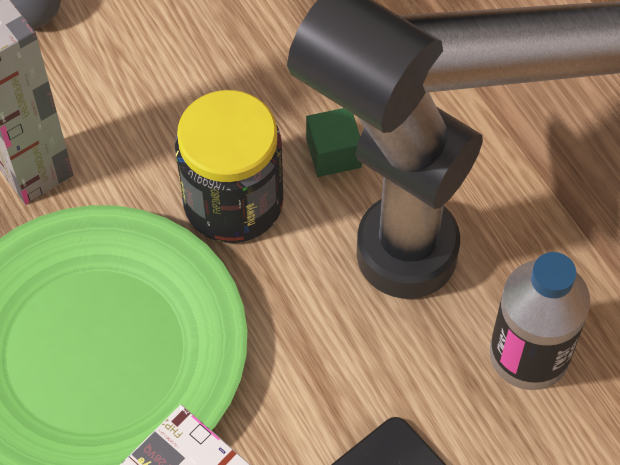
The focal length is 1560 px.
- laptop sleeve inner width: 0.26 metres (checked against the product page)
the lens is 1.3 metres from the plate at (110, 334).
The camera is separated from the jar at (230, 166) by 1.244 metres.
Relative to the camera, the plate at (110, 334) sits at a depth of 1.3 metres.
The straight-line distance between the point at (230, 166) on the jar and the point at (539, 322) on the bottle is 0.273 metres.
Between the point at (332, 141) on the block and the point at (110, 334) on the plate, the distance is 0.251 metres.
